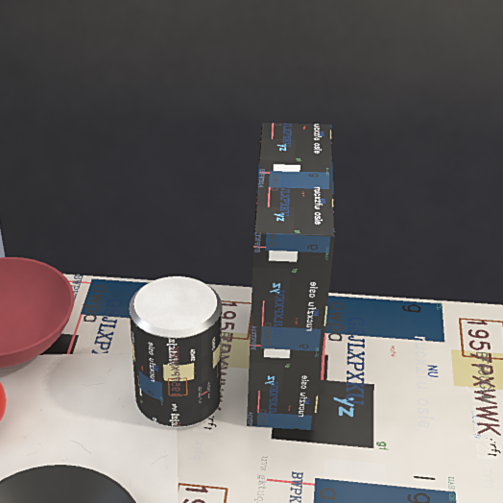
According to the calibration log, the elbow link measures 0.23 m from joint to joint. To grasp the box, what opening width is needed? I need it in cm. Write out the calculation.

Distance from the camera: about 72.0 cm
Edges: (253, 274), (330, 277)
Apparent span = sqrt((330 - 253)^2 + (277 - 274)^2) = 77 px
Focal length: about 990 px
Real span = distance from the camera * apparent span / focal length = 72.0 * 77 / 990 = 5.6 cm
